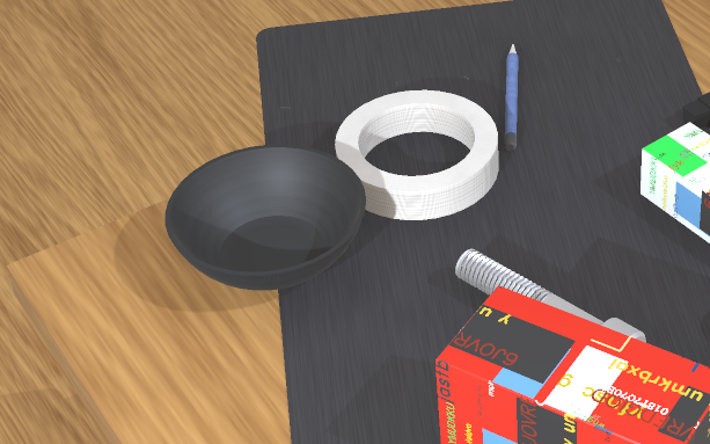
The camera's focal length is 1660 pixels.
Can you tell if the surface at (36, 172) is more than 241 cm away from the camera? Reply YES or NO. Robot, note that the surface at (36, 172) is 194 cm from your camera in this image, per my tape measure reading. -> NO
